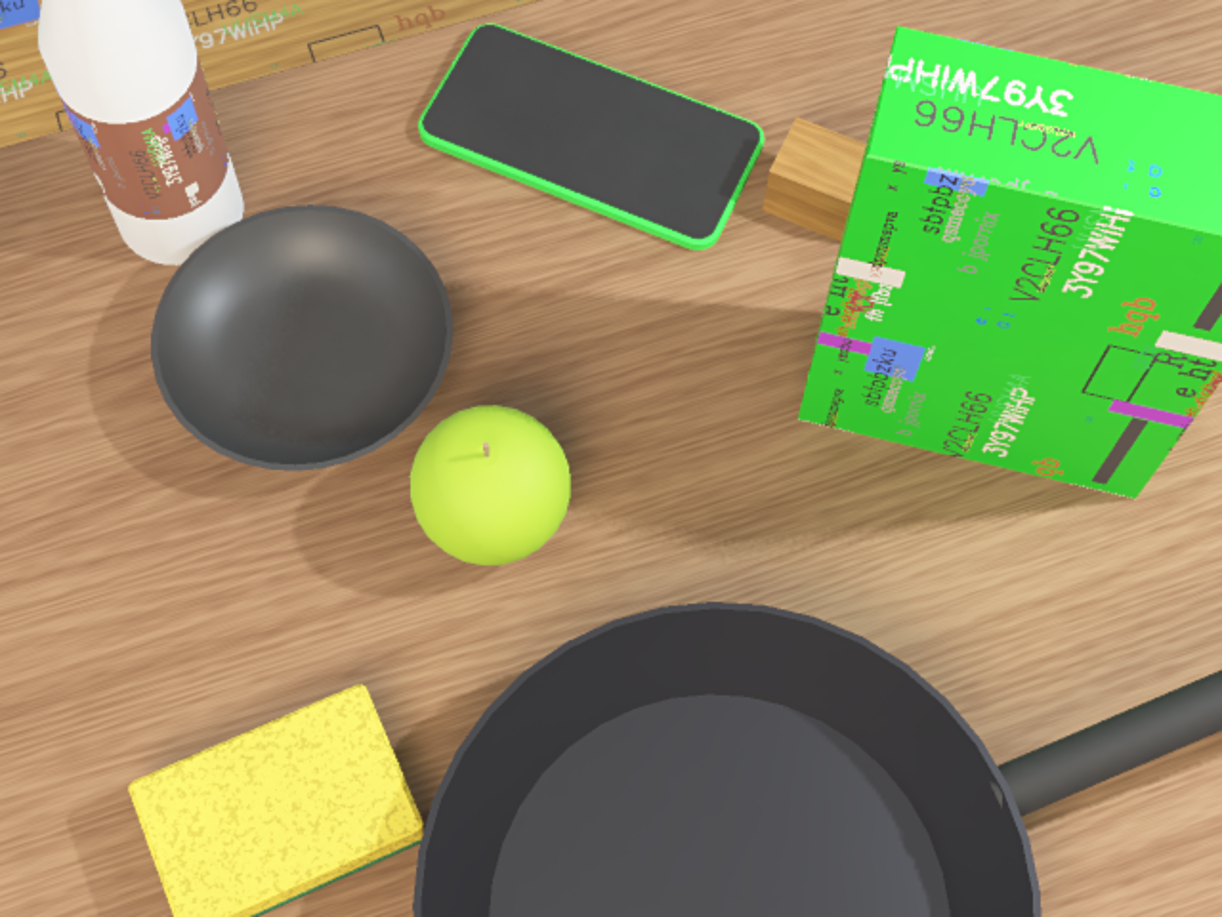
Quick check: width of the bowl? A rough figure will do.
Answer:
5 in
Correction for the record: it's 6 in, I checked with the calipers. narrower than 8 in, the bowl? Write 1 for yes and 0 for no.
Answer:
1
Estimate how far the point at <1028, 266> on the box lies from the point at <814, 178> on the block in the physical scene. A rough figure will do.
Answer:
9 in
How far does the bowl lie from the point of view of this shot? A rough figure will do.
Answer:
37 in
